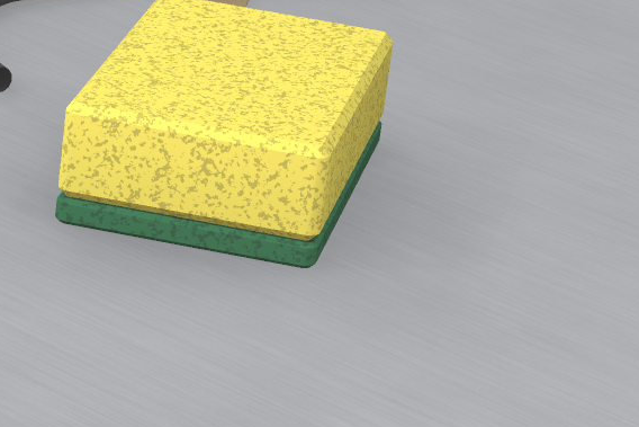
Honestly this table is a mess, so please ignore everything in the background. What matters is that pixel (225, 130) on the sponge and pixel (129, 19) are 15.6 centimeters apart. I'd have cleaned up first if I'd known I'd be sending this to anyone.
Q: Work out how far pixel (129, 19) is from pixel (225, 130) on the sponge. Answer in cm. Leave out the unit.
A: 15.6
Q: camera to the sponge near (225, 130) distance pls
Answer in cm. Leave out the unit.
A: 67.8
